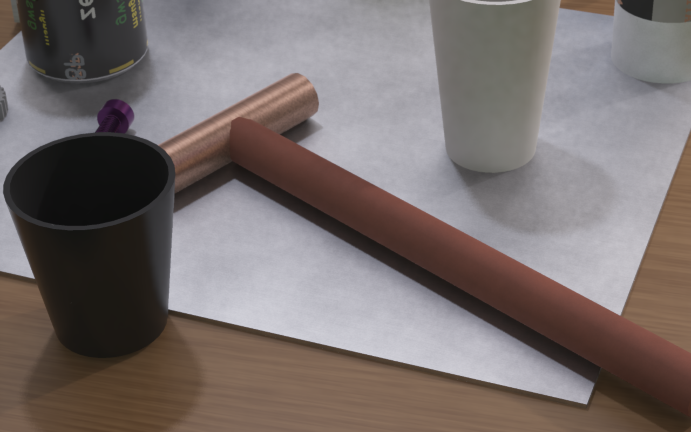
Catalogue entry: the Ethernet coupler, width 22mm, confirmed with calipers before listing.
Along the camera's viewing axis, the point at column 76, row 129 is 901mm out.
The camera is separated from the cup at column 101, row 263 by 698mm.
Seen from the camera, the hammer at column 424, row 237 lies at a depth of 771mm.
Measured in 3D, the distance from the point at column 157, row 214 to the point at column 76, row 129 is 218mm.
